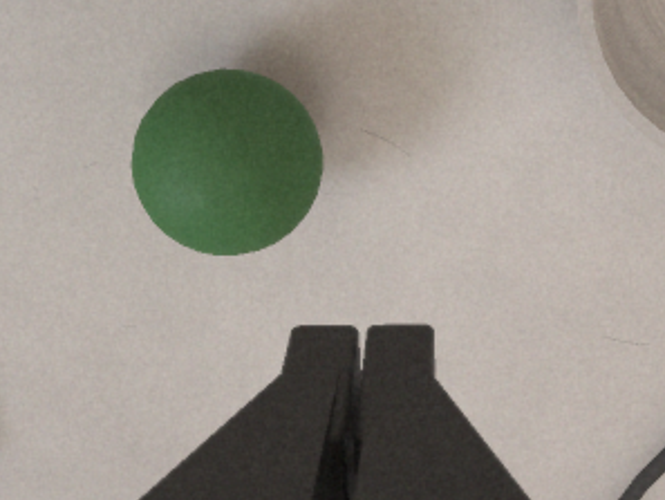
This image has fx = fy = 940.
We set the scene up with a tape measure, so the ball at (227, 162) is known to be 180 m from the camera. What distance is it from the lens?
I think there's been a mix-up: it looks like 185 millimetres, not 180 m.

